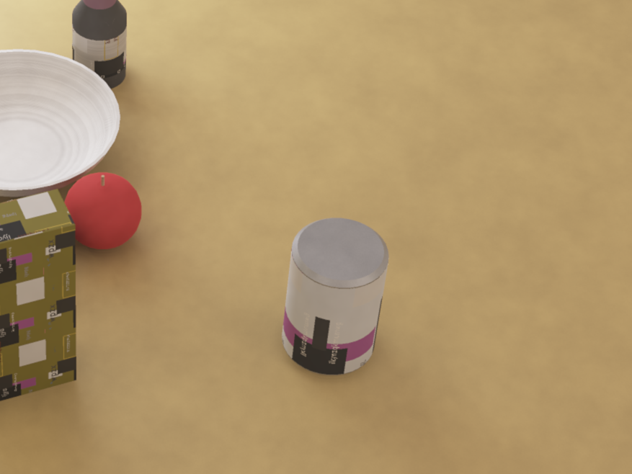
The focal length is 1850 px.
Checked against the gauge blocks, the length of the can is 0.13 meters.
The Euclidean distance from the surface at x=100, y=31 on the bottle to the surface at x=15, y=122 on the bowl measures 0.12 meters.
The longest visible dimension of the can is 0.13 meters.
